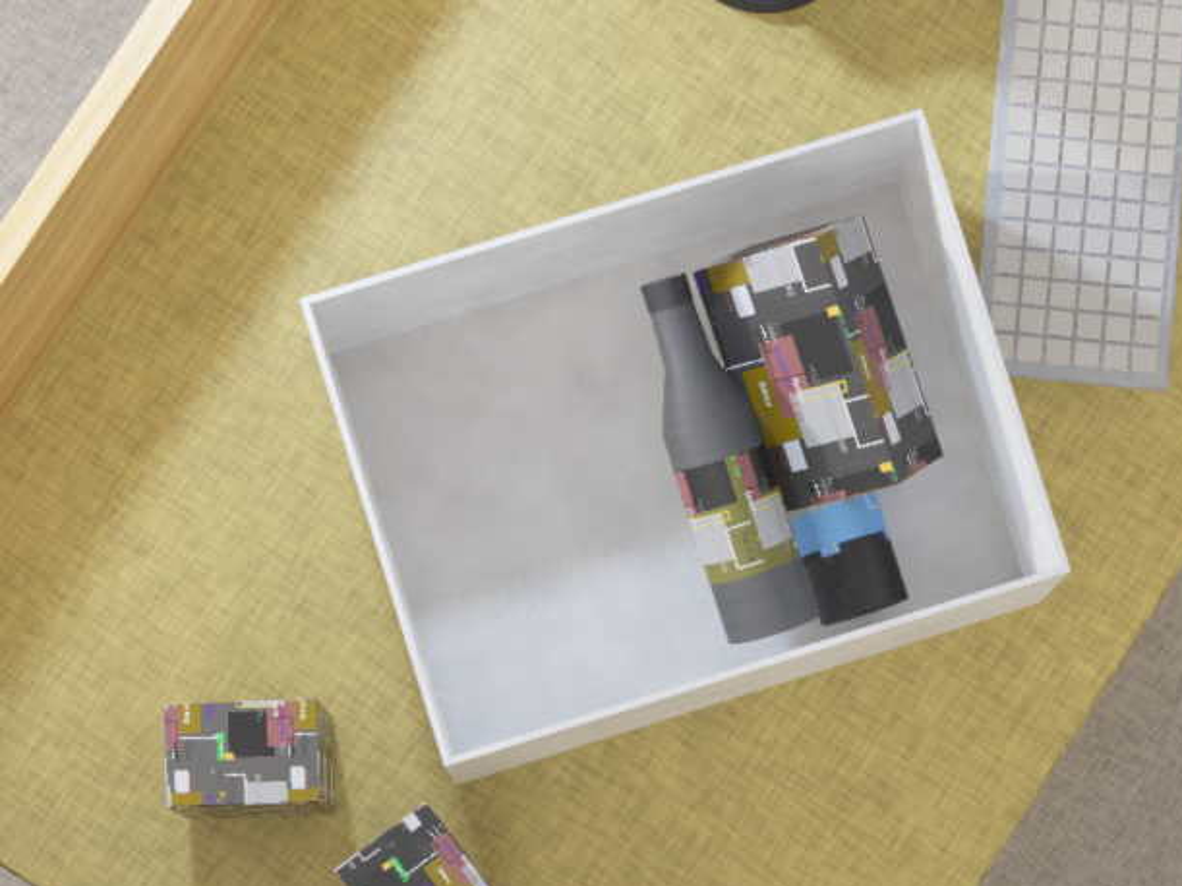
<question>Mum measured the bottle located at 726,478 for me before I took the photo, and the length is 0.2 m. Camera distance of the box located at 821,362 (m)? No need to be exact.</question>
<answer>It's 2.5 m away.</answer>
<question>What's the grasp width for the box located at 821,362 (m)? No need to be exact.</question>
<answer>0.1 m</answer>
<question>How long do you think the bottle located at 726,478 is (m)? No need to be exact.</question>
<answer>0.2 m, as you mentioned.</answer>
